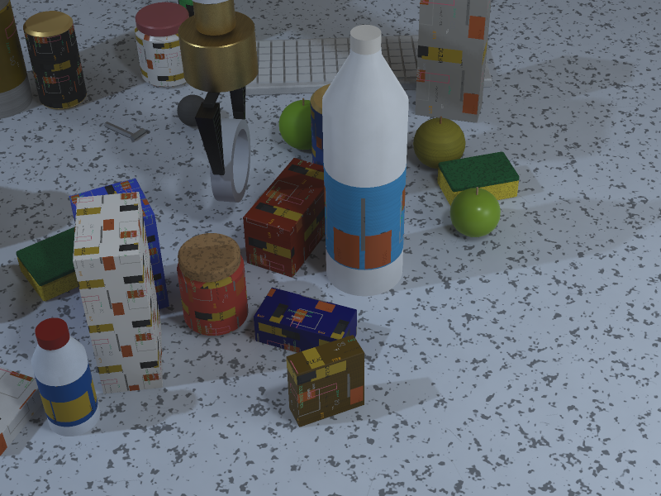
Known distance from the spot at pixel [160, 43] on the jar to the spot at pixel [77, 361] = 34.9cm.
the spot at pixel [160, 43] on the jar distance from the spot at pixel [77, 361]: 34.9cm
